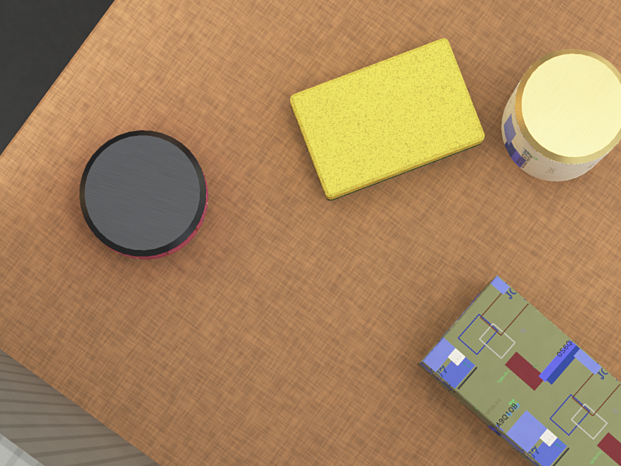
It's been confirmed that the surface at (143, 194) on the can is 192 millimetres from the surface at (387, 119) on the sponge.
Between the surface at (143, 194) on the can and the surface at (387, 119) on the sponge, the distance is 192 millimetres.
